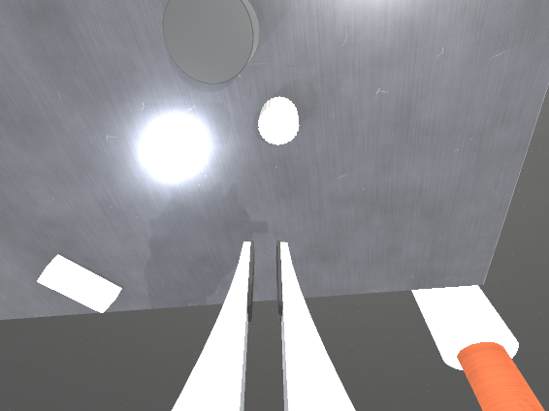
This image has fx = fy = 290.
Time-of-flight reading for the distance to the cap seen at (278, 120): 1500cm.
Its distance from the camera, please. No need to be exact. Roughly 22cm. The 1500cm figure must have the wrong number or unit.
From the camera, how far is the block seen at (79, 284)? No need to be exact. 34cm.
